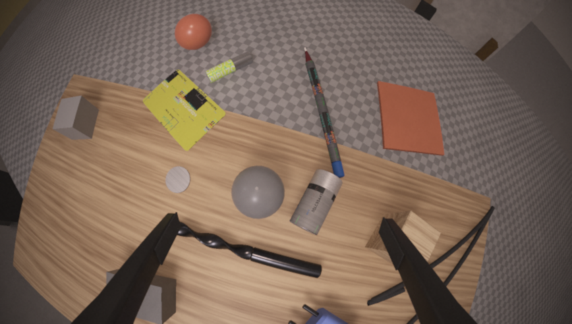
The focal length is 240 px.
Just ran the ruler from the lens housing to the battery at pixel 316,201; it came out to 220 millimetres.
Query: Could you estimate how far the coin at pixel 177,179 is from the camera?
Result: about 243 millimetres
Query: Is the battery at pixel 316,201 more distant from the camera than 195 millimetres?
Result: yep
